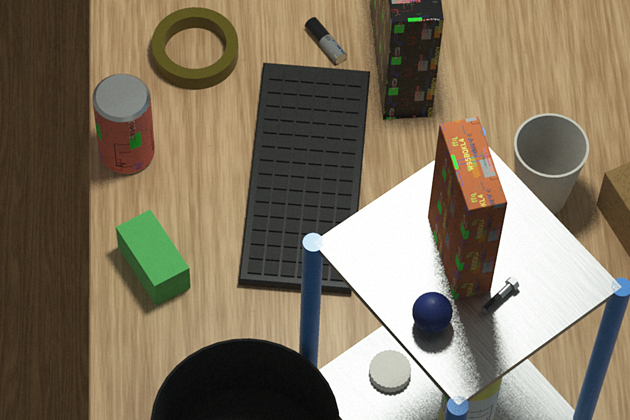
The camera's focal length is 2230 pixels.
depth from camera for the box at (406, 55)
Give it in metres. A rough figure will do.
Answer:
2.6 m
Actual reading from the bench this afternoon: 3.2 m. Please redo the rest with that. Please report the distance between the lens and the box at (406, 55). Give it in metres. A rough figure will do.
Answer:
3.2 m
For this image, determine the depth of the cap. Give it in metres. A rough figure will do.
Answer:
3.1 m
